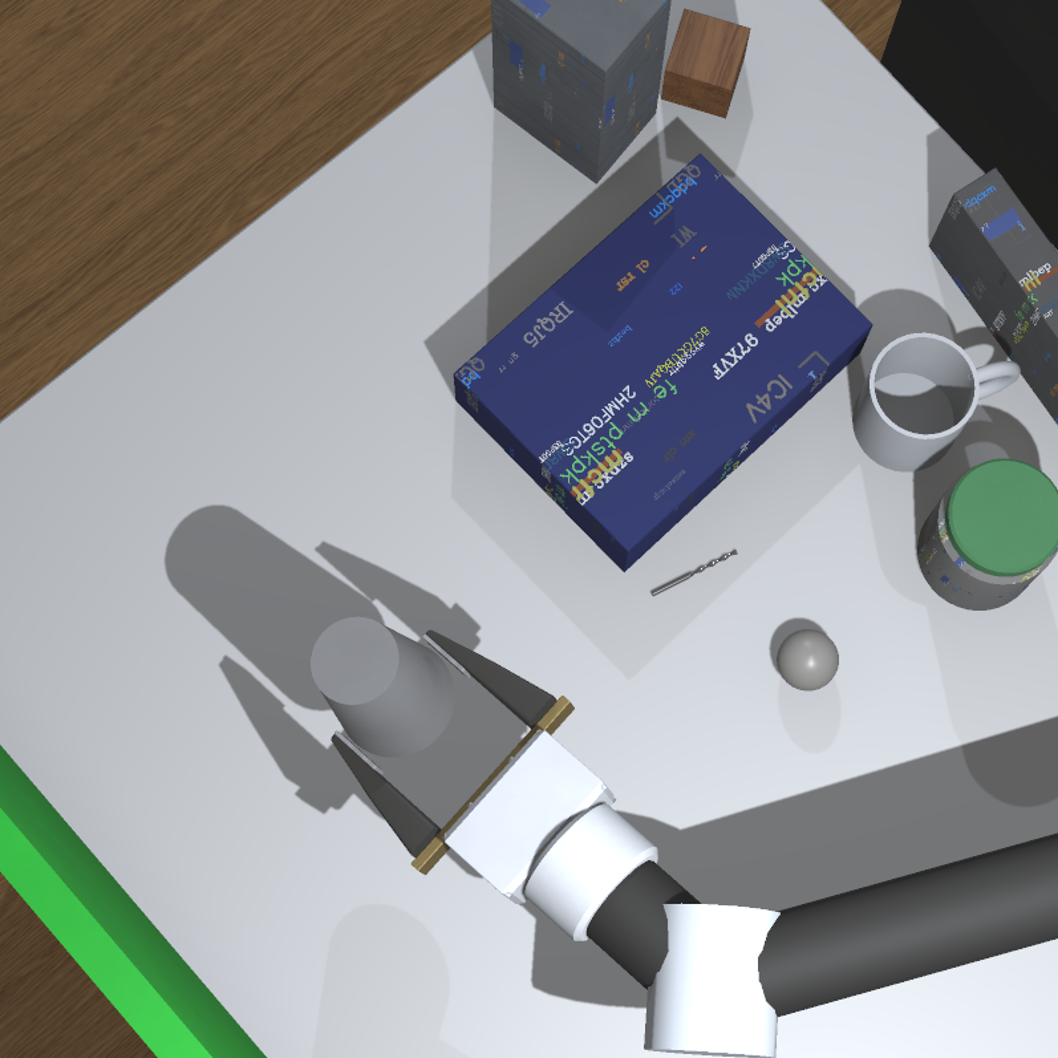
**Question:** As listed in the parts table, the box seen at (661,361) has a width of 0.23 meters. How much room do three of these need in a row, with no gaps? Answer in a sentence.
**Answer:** It works out to 0.69 meters.

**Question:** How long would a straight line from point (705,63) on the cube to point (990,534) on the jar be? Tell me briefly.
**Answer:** 0.38 meters

